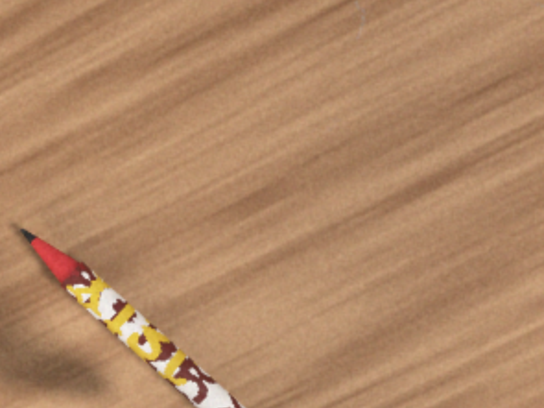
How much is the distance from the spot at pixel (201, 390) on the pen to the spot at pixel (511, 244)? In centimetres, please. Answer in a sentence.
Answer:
In the real scene, the spot at pixel (201, 390) on the pen and the spot at pixel (511, 244) are separated by 8.3 centimetres, point to point.
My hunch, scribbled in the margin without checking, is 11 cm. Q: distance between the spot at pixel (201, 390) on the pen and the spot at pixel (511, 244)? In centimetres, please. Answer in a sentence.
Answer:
Going straight from the spot at pixel (201, 390) on the pen to the spot at pixel (511, 244) covers 8.3 centimetres.
